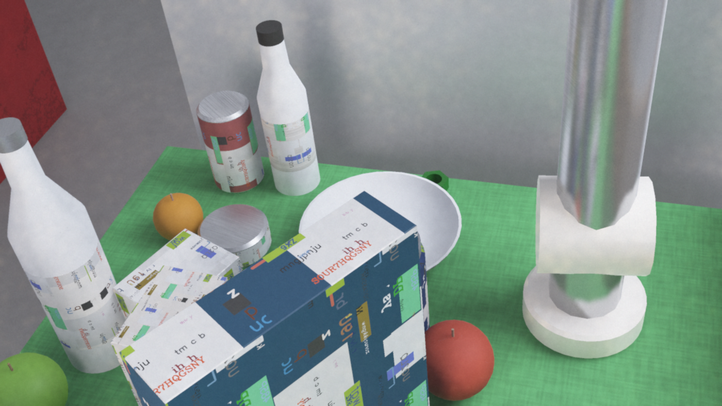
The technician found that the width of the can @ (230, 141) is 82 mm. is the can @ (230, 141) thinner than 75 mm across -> no
